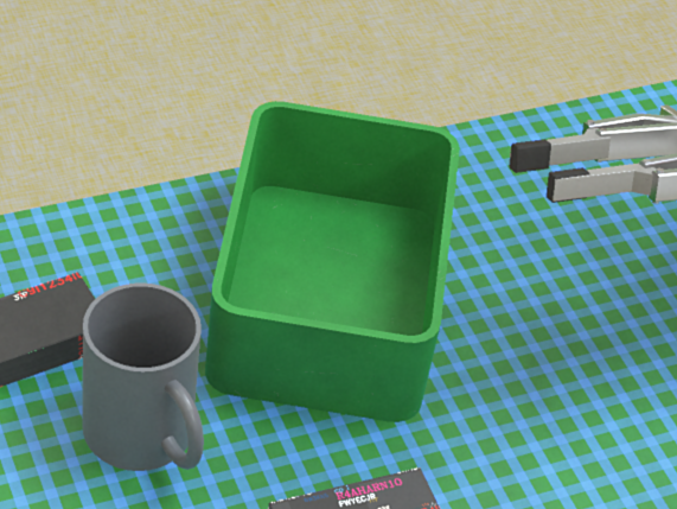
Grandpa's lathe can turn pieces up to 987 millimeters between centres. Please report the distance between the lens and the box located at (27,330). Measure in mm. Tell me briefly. The box located at (27,330) sits about 1183 millimeters away.
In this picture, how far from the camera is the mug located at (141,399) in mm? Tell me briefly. The mug located at (141,399) sits about 1091 millimeters away.
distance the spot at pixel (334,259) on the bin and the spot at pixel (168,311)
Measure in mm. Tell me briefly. Roughly 198 millimeters in a straight line.
